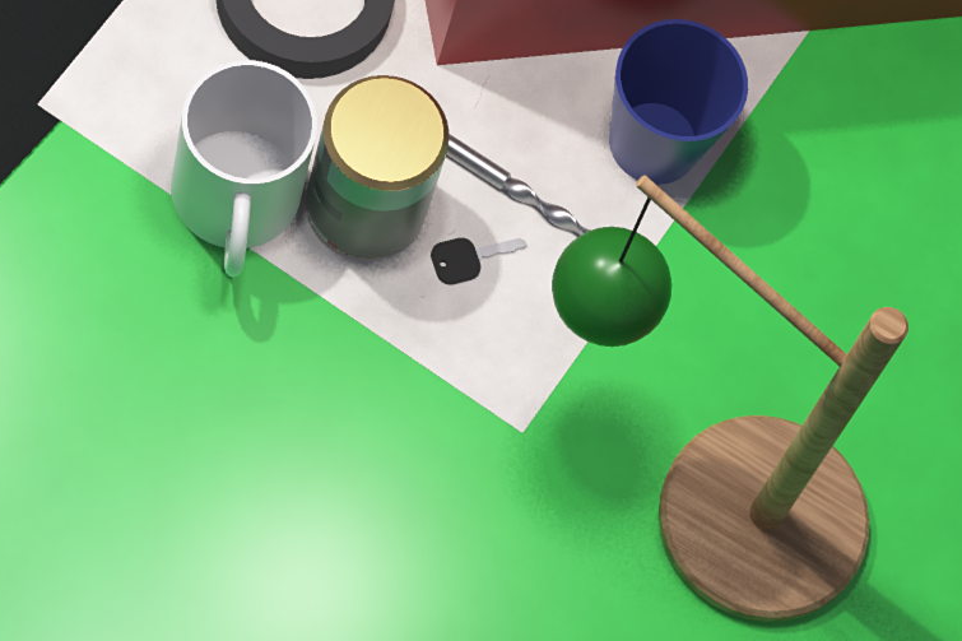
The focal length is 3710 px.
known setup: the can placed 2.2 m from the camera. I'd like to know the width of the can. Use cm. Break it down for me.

Distance from the camera = 220.0 cm (given)
Edges: (316, 151), (436, 181)
Span in pixels = √((436 - 316)² + (181 - 151)²) = 124 px
Real span = distance from the camera × span in pixels / focal length = 220.0 × 124 / 3710 = 7.4 cm
